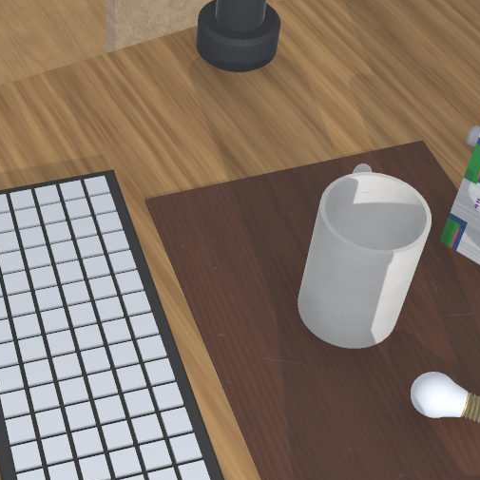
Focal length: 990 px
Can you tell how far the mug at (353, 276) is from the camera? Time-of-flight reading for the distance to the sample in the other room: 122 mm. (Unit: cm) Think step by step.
True span: about 11.9 cm
Endpoints: (328, 343), (389, 175)
Apparent span = sqrt((389 - 328)^2 + (343 - 175)^2) = 179 px
Depth = focal length * true span / apparent span = 990 * 11.9 / 179 = 65.8 cm
